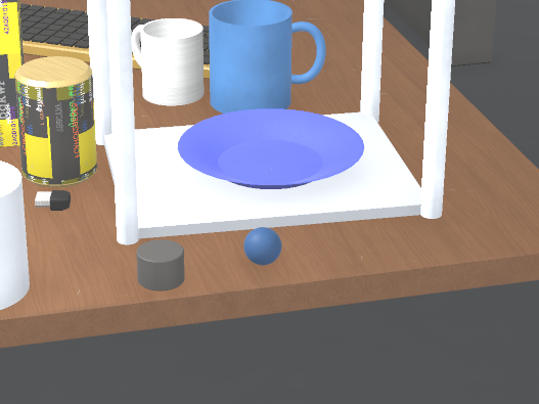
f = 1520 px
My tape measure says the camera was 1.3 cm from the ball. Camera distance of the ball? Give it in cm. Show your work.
1.3 cm can't be right, so I'll go by the picture.
Actual span ≈ 3.2 cm
Endpoints: (249, 259), (276, 232)
Span in pixels = sqrt((276 - 249)^2 + (259 - 232)^2) = 38 px
Depth = focal length * actual span / span in pixels = 1520 * 3.2 / 38 = 128.0 cm
